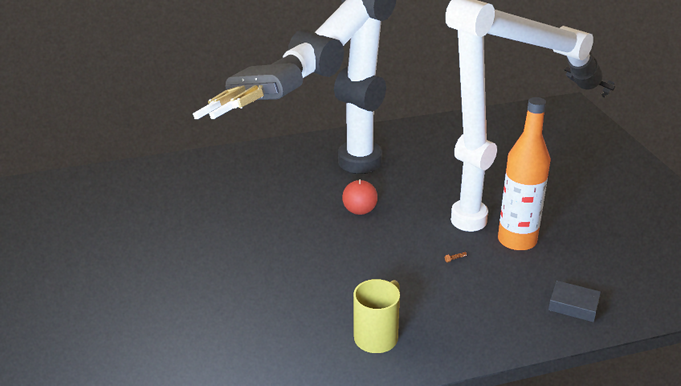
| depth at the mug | 123 cm. |
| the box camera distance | 133 cm. |
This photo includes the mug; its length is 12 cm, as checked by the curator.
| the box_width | 8 cm. |
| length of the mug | 12 cm. |
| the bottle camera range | 141 cm. |
